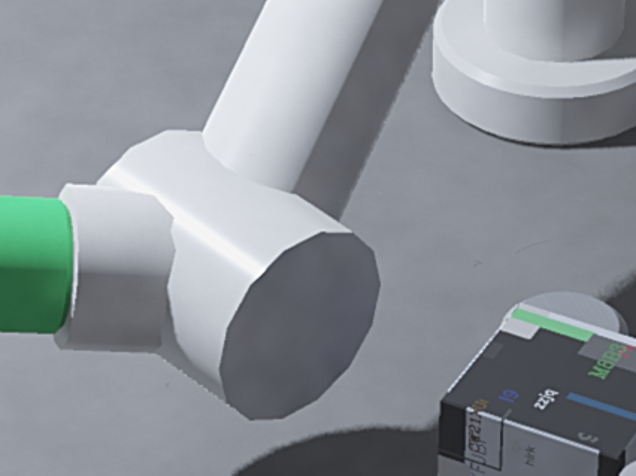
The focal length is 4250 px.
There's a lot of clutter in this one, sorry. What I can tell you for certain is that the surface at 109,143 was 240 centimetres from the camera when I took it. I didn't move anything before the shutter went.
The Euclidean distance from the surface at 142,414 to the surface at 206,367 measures 18 centimetres.
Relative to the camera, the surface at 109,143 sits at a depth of 240 centimetres.
